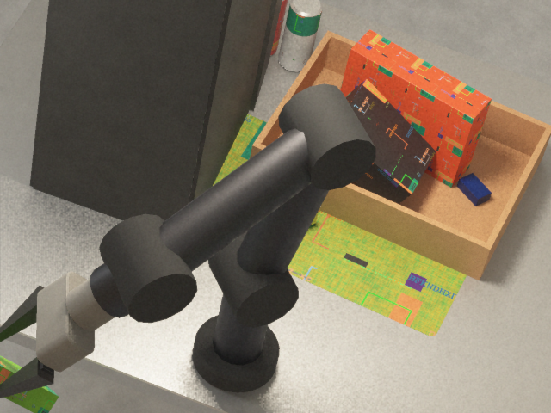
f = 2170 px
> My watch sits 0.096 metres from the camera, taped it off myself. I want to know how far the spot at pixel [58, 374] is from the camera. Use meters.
~3.95 metres.
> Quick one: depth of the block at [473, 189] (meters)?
~3.43 metres.
